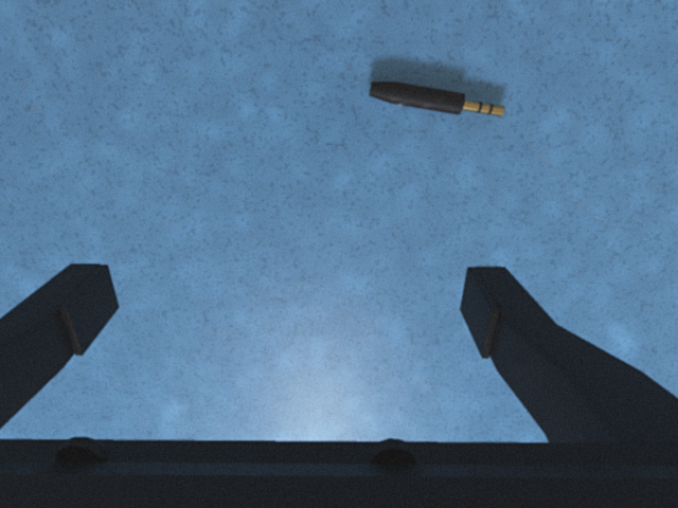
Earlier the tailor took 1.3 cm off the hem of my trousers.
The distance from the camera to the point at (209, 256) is 17 cm.
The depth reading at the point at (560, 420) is 7 cm.
